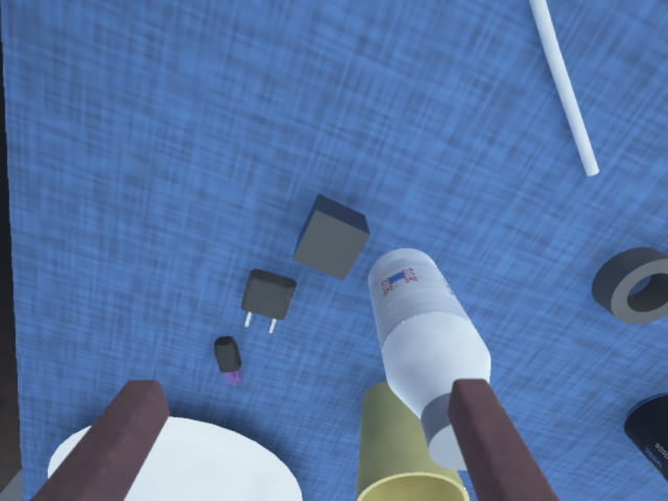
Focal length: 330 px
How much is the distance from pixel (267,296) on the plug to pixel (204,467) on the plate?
0.226 m
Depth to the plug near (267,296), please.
0.23 m
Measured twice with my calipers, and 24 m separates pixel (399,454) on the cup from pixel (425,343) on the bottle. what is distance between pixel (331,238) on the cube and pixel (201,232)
0.096 m
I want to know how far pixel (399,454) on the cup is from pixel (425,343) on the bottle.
It looks closer to 0.116 m, so I'd double-check that 24 m.
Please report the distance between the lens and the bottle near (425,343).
0.148 m
